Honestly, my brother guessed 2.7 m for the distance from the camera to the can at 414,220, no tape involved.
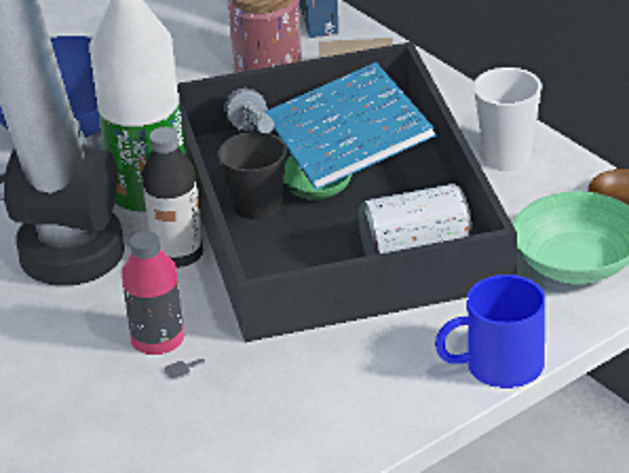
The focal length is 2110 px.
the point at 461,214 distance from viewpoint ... 2.3 m
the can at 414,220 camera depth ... 2.3 m
